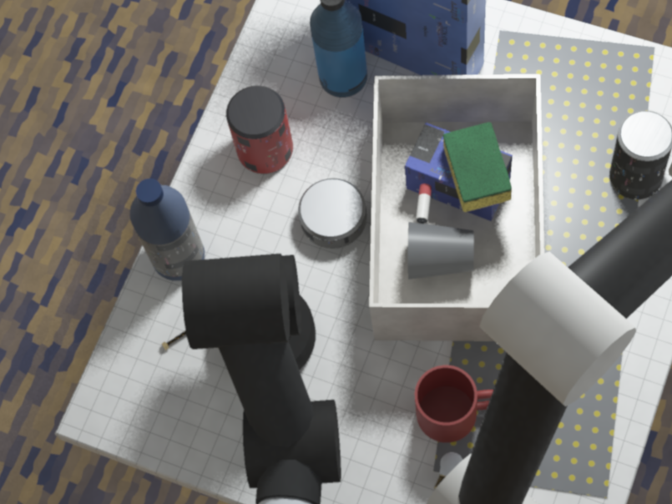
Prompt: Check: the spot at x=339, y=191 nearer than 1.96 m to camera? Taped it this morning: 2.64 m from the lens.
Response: No

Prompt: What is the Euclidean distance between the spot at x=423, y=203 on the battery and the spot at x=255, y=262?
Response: Approximately 0.51 m

